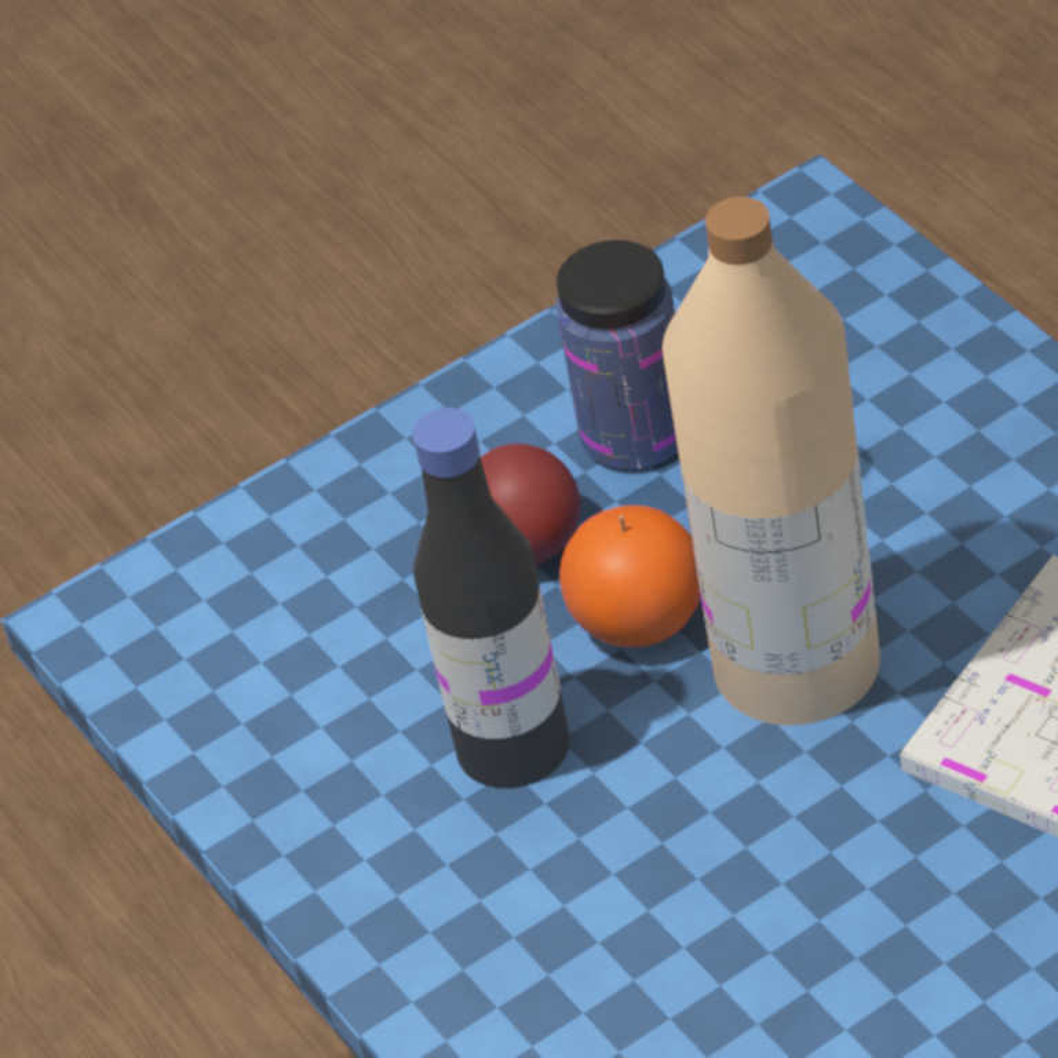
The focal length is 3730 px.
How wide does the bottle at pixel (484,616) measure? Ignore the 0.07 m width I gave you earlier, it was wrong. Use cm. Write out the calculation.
Depth ≈ 183.7 cm
Edges: (421, 611), (539, 584)
Apparent size = sqrt((539 - 421)^2 + (611 - 584)^2) = 121 px
Real size = depth * apparent size / focal length = 183.7 * 121 / 3730 = 6.0 cm
